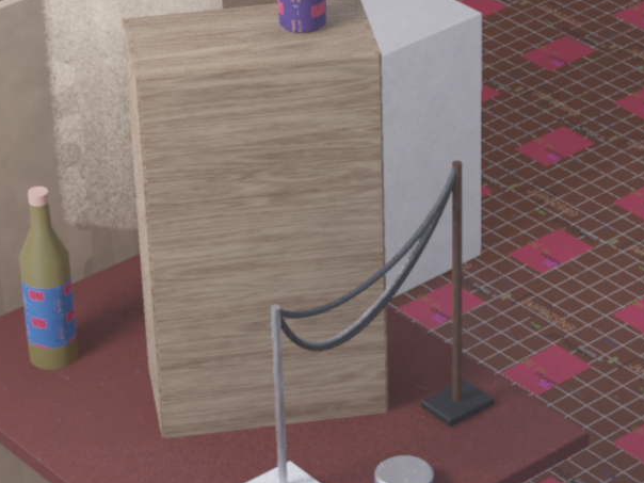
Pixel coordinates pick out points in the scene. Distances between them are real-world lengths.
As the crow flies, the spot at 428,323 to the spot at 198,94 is 178 cm.
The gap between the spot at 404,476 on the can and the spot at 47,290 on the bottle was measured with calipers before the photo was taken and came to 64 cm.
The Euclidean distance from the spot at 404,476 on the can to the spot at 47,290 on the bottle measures 64 cm.
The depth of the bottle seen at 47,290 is 415 cm.
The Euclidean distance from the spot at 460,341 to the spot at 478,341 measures 136 cm.
